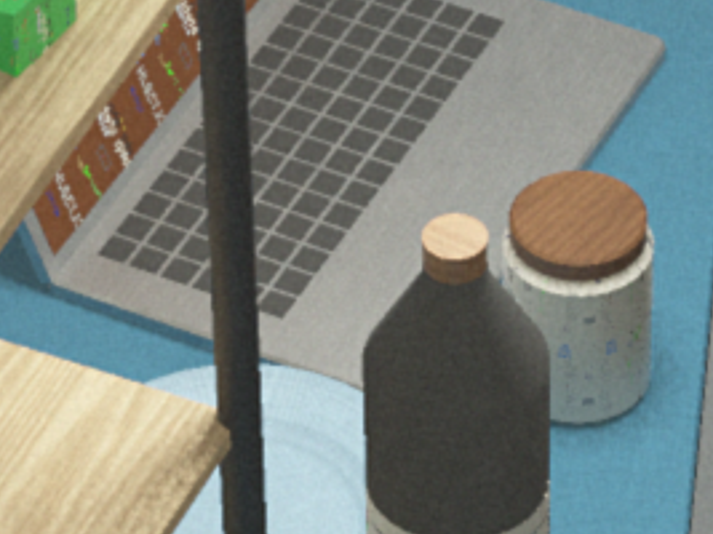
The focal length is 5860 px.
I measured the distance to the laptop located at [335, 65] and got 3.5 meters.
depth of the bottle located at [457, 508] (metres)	2.98
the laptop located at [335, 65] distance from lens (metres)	3.5
